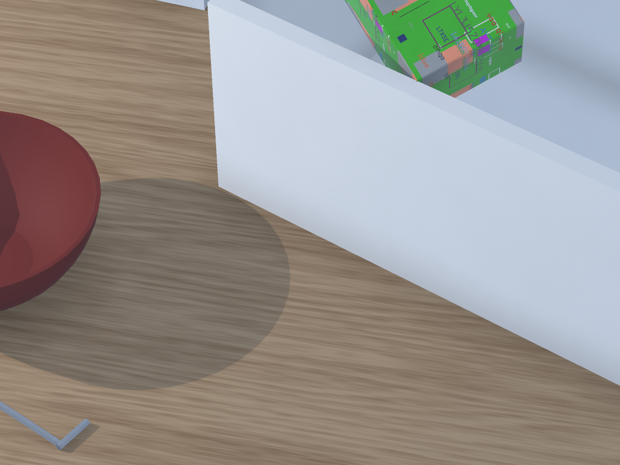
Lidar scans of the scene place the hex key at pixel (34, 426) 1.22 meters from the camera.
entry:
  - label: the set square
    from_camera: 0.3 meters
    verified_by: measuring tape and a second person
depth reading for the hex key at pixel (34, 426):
1.22 meters.
